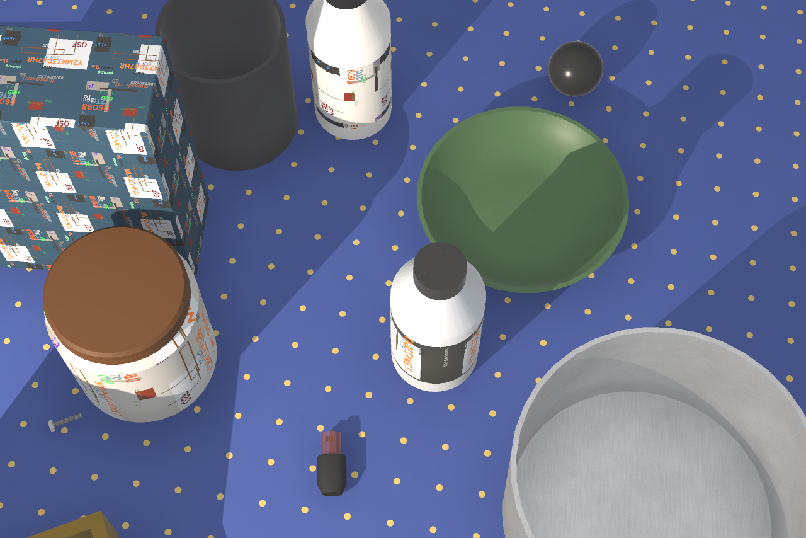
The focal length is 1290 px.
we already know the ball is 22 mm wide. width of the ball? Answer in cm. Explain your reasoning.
Actual size ≈ 2.2 cm (your figure)
So the width is 2.2 cm.
